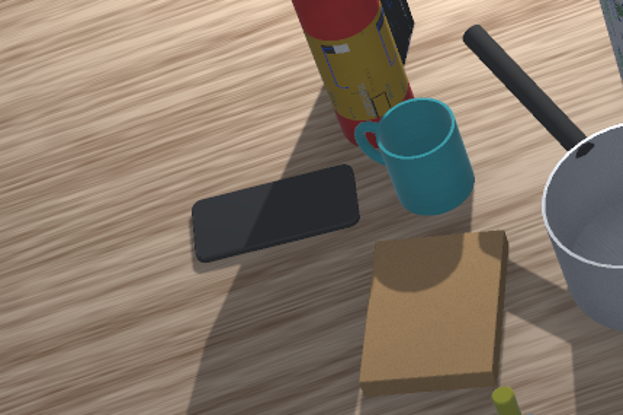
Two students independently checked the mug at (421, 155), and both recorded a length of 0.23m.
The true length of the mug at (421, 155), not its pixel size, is 0.23m.
